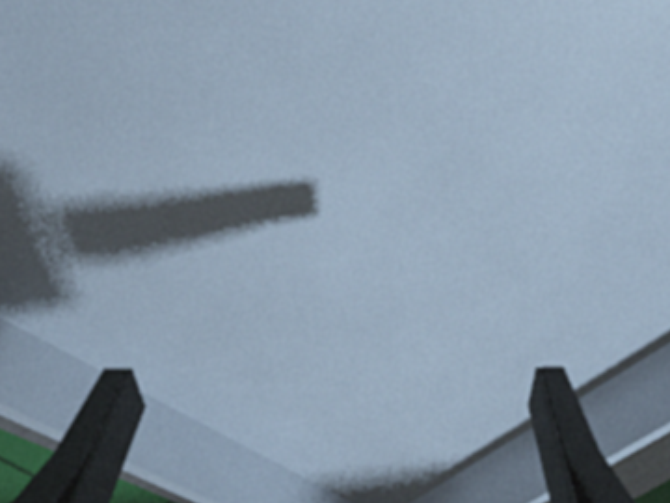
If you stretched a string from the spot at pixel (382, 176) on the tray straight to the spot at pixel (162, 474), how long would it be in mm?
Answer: about 140 mm
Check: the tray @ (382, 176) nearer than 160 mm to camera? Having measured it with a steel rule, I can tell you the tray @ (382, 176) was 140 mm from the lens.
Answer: yep
